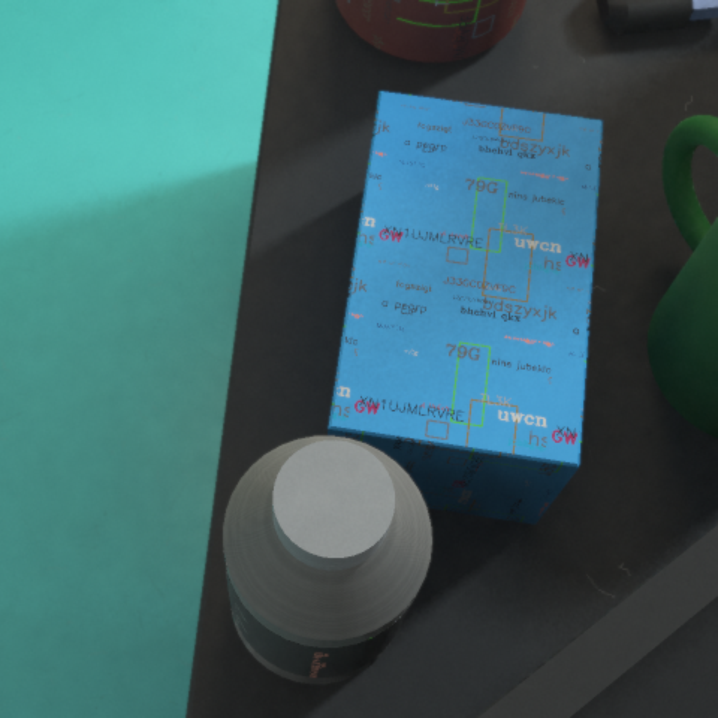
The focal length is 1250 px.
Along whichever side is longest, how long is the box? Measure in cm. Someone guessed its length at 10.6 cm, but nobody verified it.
about 13.3 cm
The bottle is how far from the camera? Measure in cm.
about 30.1 cm
